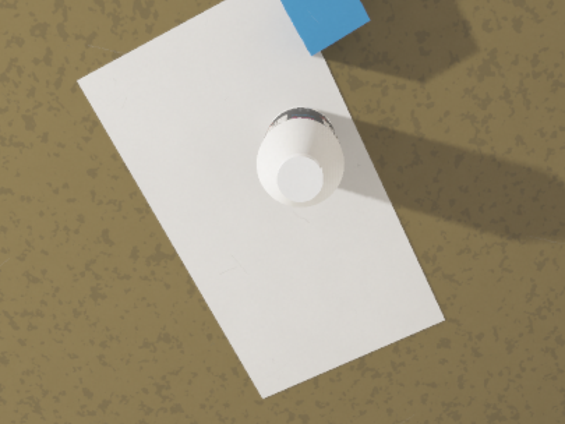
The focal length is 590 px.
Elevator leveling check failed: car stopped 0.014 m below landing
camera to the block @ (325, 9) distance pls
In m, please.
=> 0.463 m.
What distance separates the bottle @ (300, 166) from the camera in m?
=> 0.382 m.
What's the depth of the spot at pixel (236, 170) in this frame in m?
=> 0.557 m.
